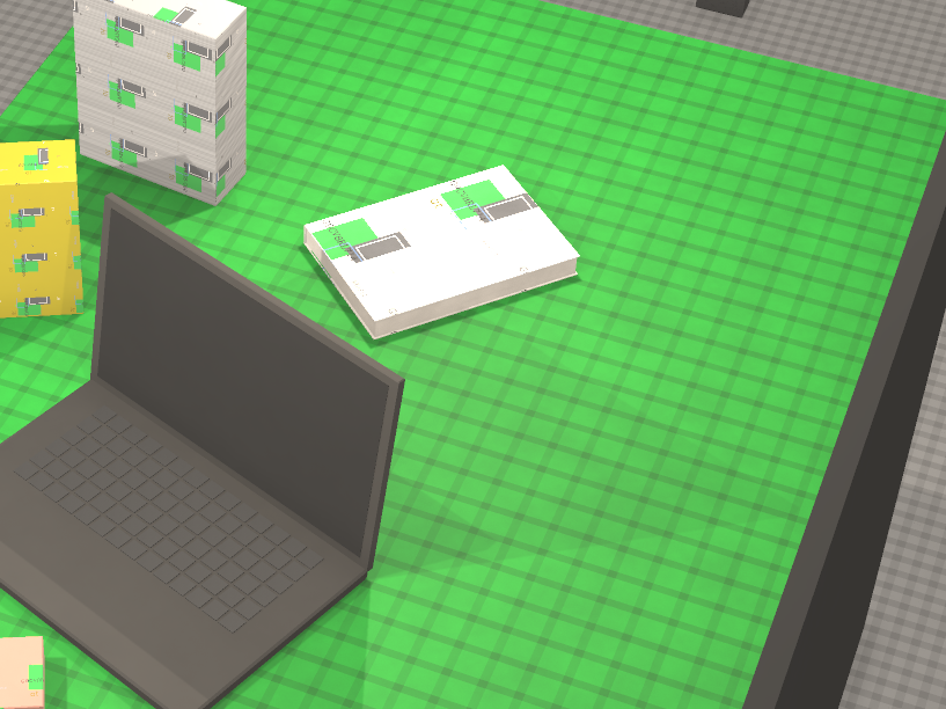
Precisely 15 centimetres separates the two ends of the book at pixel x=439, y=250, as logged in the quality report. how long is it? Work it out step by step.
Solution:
Real span = 15.0 cm (from the question)
No estimate is needed, so the answer is 15.0 cm.
